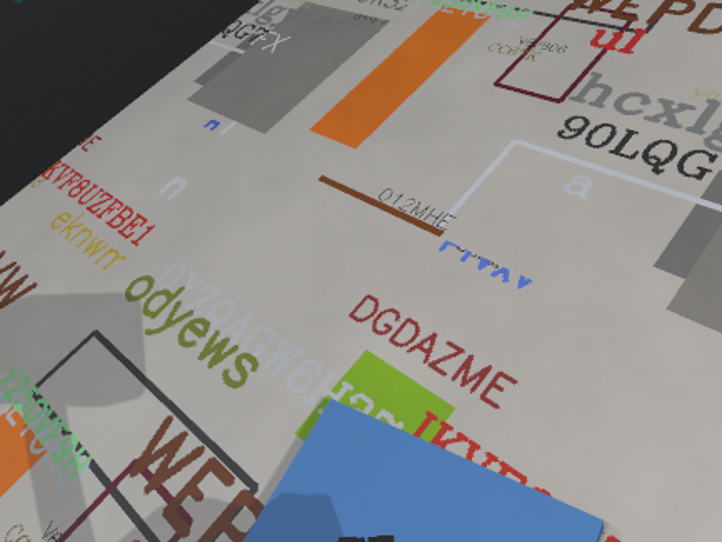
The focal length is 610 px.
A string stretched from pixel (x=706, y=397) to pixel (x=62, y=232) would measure 32.9 cm.
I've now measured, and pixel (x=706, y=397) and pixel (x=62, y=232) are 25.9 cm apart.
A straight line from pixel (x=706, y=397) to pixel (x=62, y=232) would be 25.9 cm long.
